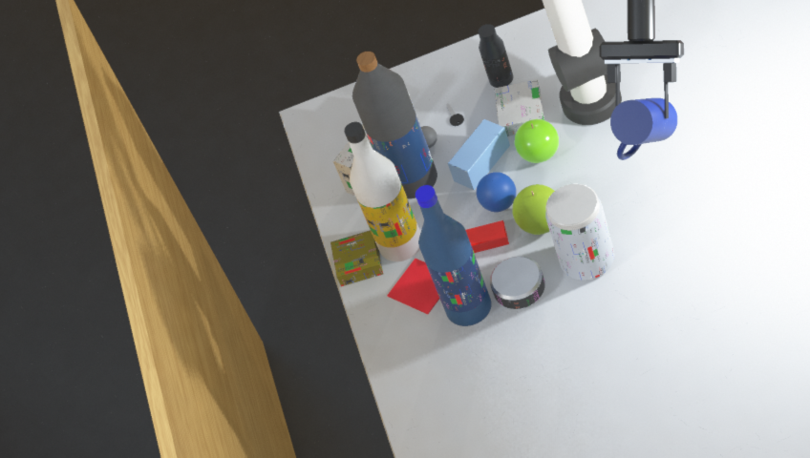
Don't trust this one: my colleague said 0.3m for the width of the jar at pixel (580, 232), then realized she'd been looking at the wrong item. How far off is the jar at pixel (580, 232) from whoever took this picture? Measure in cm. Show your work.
True span ≈ 8.6 cm
Edge pixels: (553, 239), (606, 224)
Span in pixels = √((606 - 553)² + (239 - 224)²) = 55 px
Focal length ≈ 1820 px
Depth = focal length × true span / span in pixels = 1820 × 8.6 / 55 = 284.6 cm
